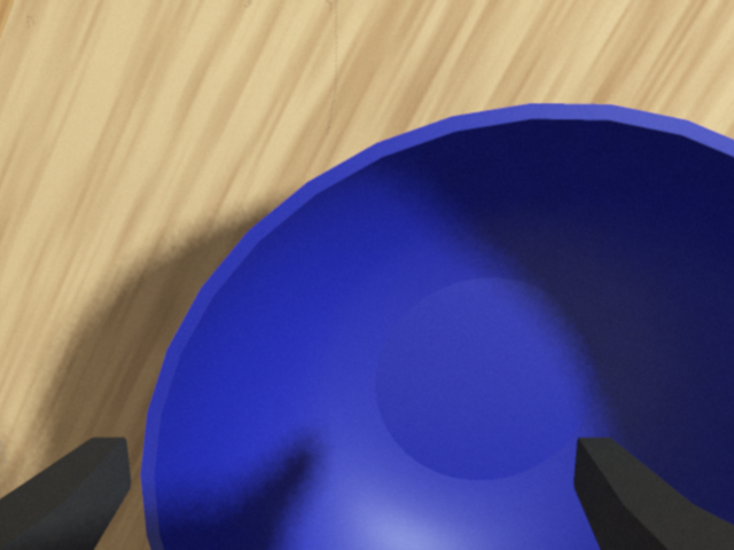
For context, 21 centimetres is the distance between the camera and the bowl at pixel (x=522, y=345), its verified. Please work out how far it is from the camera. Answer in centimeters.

21 centimetres.

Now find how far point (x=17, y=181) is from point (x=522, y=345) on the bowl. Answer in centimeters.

16.5 centimetres

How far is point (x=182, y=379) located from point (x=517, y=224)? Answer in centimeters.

Straight line: 10.4 centimetres.

